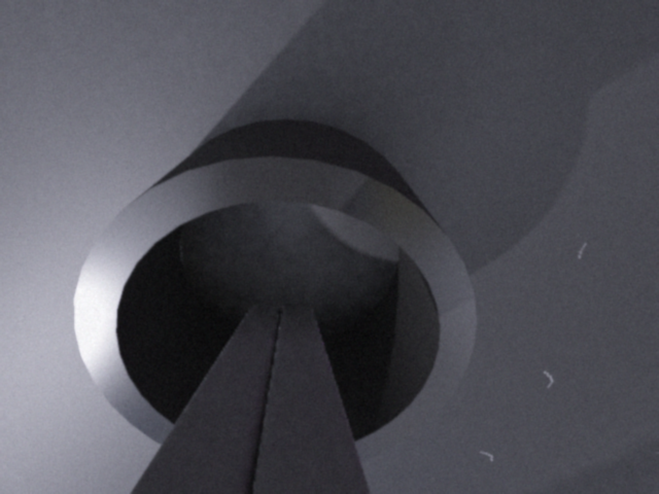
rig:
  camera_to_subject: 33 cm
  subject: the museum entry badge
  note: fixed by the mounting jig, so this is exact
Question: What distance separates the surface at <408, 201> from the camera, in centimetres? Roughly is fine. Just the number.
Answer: 8

